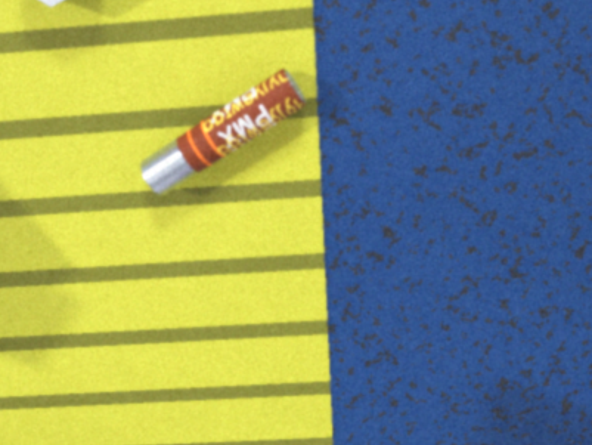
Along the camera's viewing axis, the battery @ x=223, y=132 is 16.1 cm out.
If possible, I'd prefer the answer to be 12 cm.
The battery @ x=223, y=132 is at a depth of 16.1 cm.
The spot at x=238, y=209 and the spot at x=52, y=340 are 7.2 cm apart.
